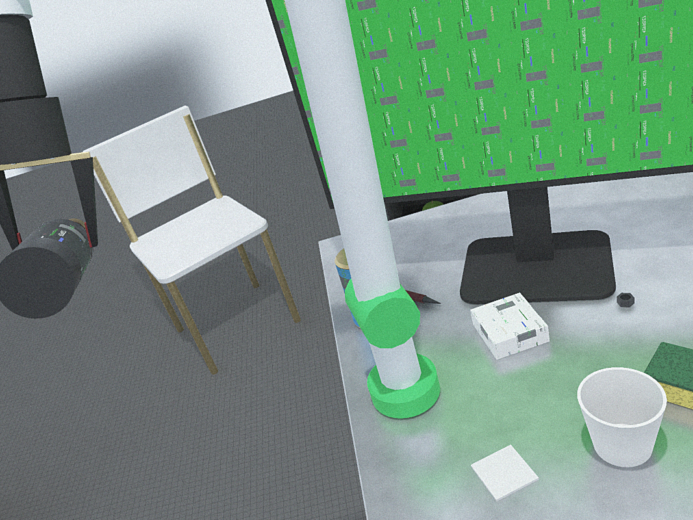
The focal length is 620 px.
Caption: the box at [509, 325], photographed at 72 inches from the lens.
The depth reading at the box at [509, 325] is 72 inches.
